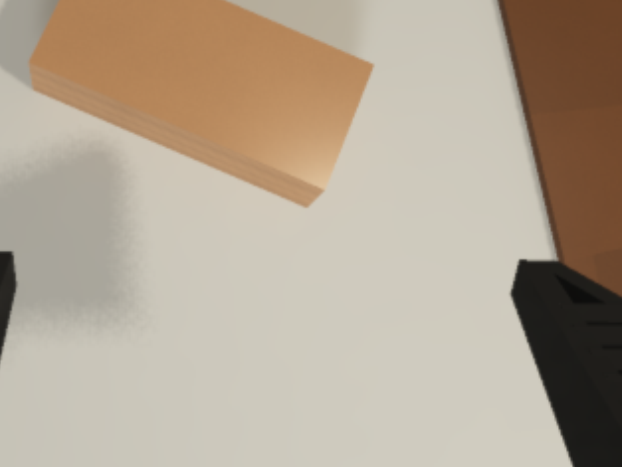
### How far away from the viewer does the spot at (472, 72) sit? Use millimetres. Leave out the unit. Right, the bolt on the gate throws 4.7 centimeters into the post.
226

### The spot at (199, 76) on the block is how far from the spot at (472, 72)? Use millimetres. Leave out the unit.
69

